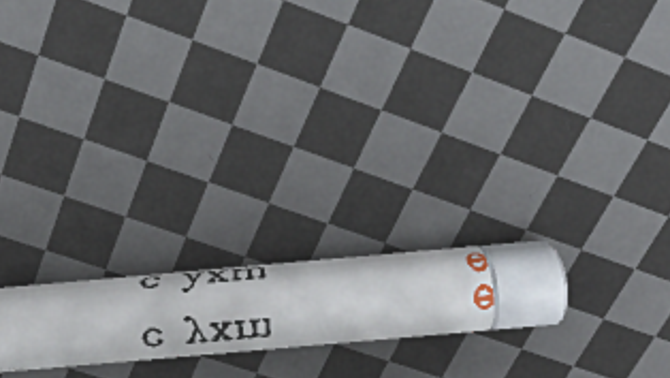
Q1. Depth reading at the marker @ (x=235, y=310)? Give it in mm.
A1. 168 mm

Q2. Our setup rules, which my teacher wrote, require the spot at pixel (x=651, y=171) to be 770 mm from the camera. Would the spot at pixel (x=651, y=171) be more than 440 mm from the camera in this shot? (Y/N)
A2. N

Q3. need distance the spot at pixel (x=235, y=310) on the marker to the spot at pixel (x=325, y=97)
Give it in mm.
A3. 45 mm

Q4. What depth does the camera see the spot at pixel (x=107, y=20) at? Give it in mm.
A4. 158 mm

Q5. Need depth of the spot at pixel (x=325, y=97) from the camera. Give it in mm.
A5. 170 mm

